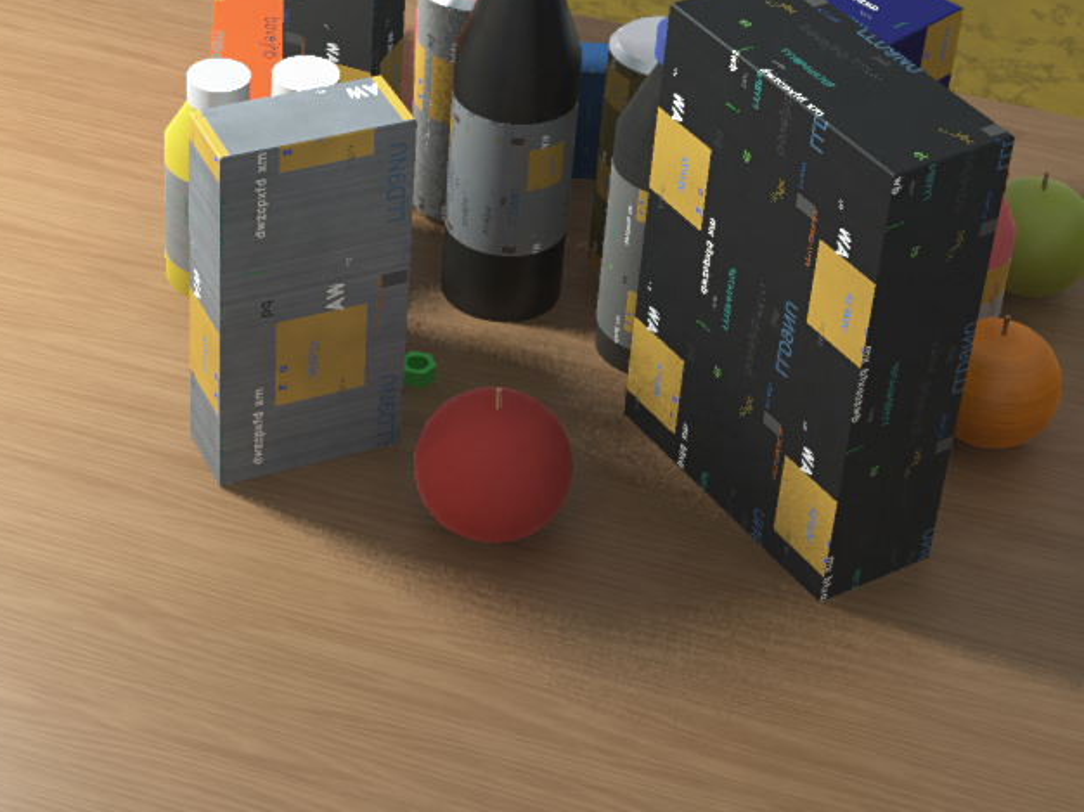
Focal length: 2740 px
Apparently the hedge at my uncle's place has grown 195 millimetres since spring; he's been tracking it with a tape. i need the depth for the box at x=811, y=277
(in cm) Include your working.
Physical size ~ 23.5 cm
Edges: (748, 532), (853, 19)
Size in the image = sqrt((853 - 748)**2 + (532 - 19)**2) = 524 px
Distance = focal length * physical size / size in the image = 2740 * 23.5 / 524 = 122.9 cm
